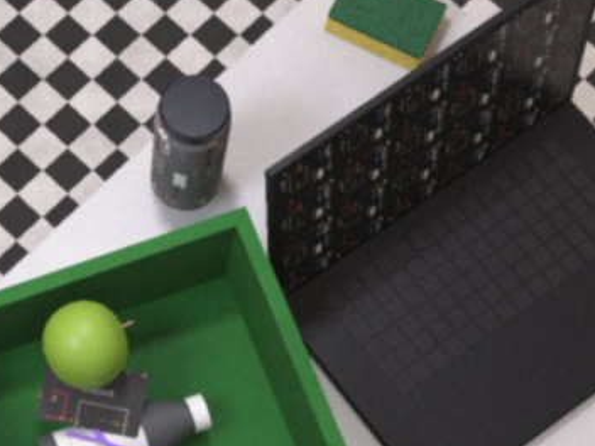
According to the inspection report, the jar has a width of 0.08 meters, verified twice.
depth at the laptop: 1.94 meters.
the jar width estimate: 0.08 meters.
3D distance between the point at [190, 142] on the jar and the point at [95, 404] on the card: 0.31 meters.
